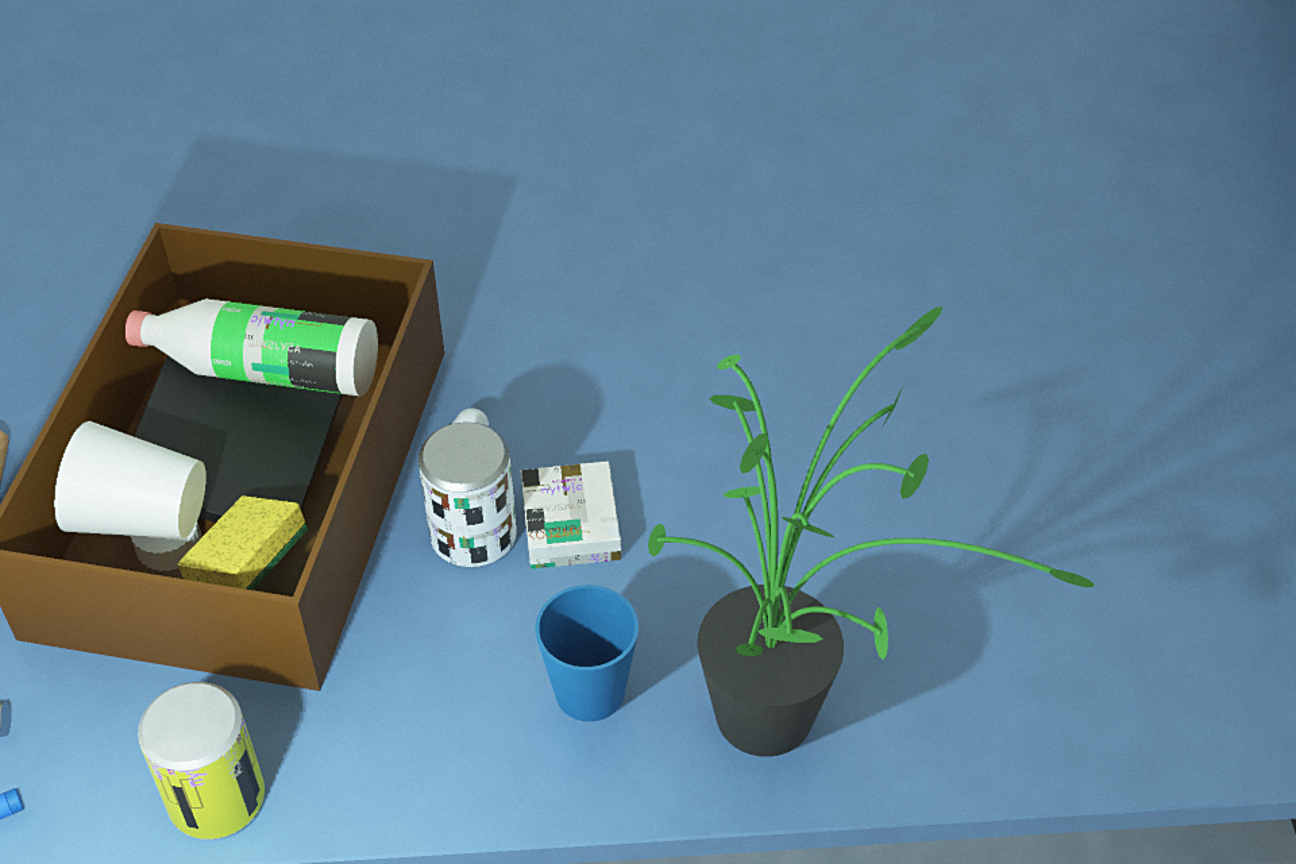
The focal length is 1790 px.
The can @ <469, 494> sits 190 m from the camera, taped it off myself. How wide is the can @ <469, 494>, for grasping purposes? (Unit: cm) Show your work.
190 m can't be right, so I'll go by the picture.
Distance ~ 146.2 cm
Endpoints: (424, 498), (512, 490)
Apparent size = sqrt((512 - 424)**2 + (498 - 490)**2) = 88 px
True size = distance * apparent size / focal length = 146.2 * 88 / 1790 = 7.2 cm
